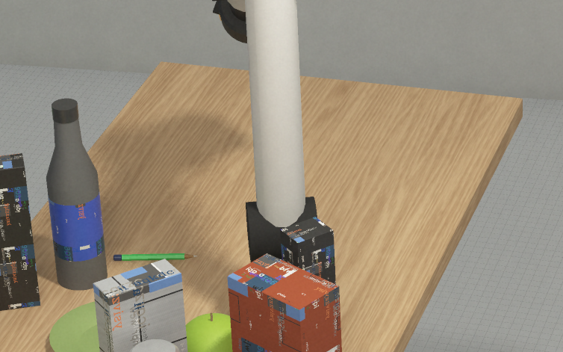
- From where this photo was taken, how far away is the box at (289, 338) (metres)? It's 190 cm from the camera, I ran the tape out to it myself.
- 1.9 m
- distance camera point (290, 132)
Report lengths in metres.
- 1.97 m
